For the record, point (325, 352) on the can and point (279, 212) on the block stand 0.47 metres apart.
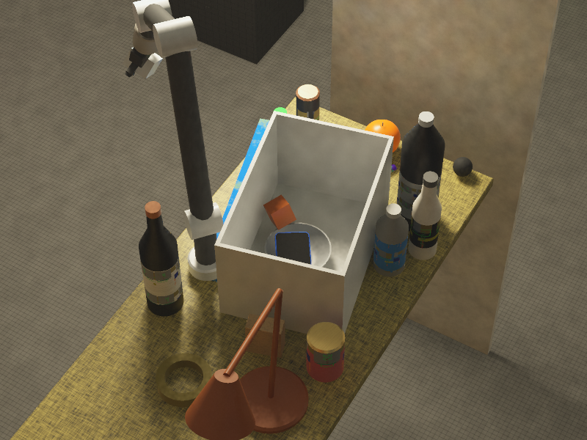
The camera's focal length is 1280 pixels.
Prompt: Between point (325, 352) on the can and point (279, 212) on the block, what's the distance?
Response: 0.47 metres

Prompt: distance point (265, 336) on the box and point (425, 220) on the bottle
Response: 0.5 metres

